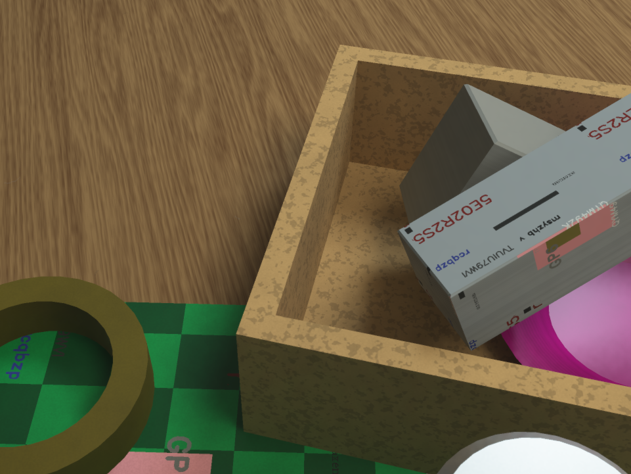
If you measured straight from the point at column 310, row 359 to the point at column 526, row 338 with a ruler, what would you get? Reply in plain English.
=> As the crow flies, the point at column 310, row 359 to the point at column 526, row 338 is 5 inches.
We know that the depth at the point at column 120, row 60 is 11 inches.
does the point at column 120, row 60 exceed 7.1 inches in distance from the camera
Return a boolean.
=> True
